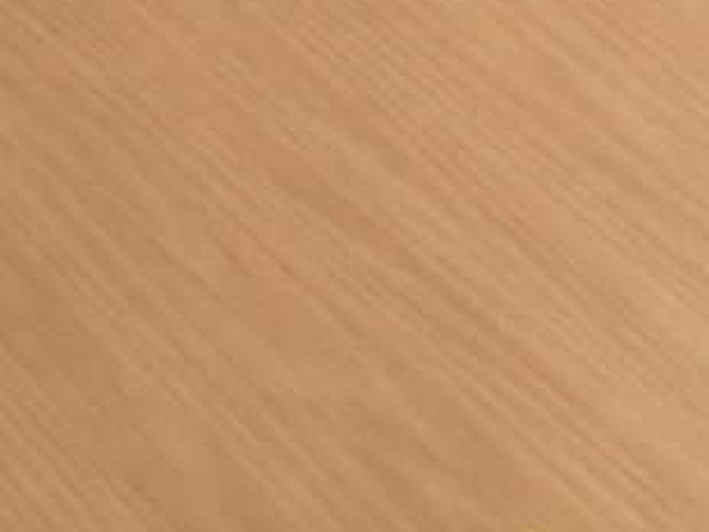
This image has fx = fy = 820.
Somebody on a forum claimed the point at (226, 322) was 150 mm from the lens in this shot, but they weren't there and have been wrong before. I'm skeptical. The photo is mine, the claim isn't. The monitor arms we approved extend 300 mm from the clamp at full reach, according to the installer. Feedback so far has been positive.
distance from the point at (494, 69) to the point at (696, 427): 91 mm
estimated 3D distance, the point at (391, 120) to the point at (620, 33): 60 mm
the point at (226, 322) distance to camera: 175 mm
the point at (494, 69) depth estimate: 194 mm
